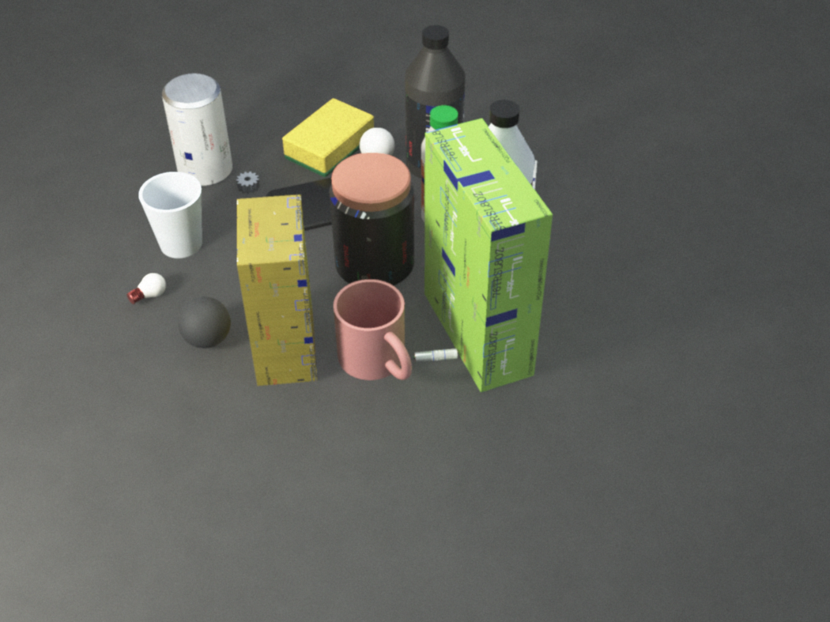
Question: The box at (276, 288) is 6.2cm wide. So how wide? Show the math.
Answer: Real size = 6.2 cm (as stated)
No estimate is needed, so the answer is 6.2 cm.
